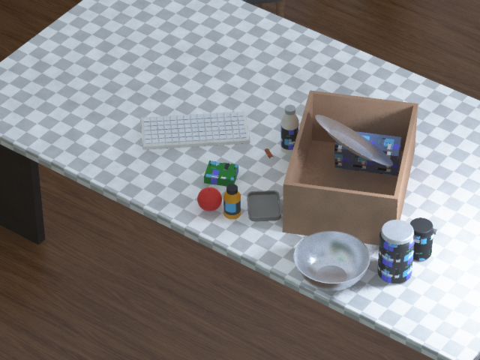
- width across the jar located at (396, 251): 9 cm
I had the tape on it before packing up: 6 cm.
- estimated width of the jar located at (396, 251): 6 cm
